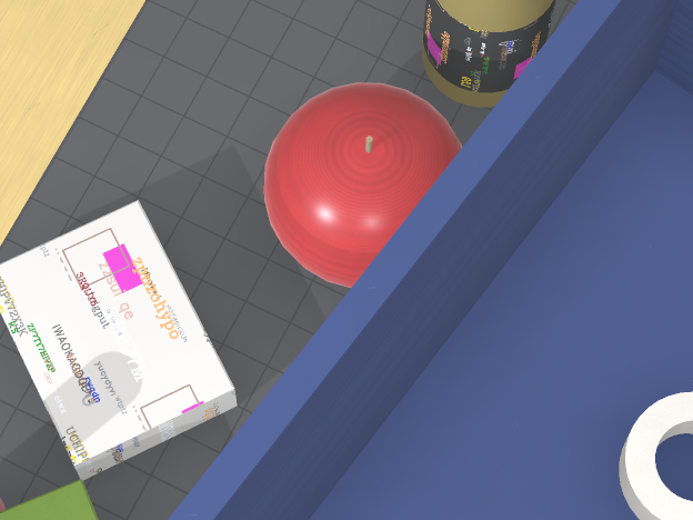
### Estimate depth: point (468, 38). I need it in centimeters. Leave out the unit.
86

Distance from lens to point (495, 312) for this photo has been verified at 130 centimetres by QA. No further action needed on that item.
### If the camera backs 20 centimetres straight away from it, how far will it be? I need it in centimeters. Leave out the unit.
150

